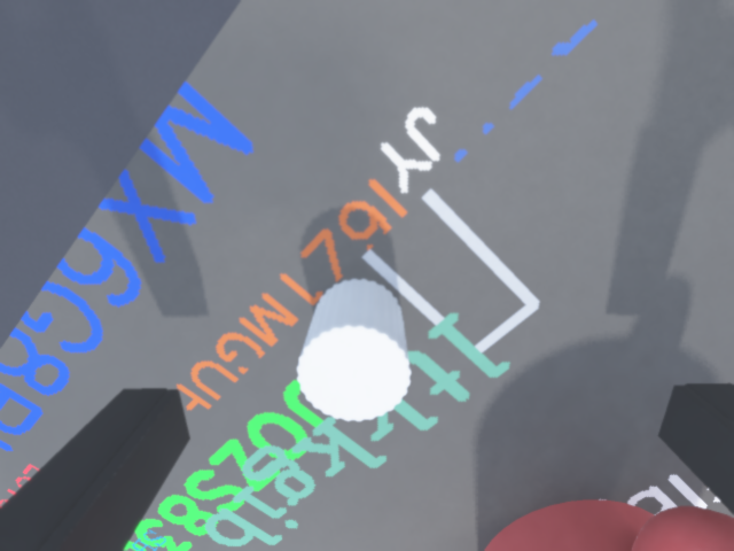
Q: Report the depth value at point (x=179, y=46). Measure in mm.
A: Roughly 77 mm from the viewpoint.
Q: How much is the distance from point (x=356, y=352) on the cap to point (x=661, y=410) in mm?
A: The distance is about 96 mm.
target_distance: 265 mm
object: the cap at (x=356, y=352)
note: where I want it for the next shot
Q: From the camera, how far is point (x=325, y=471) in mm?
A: Roughly 118 mm.
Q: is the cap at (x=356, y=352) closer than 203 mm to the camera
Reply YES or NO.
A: YES
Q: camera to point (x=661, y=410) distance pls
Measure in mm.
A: Around 107 mm.
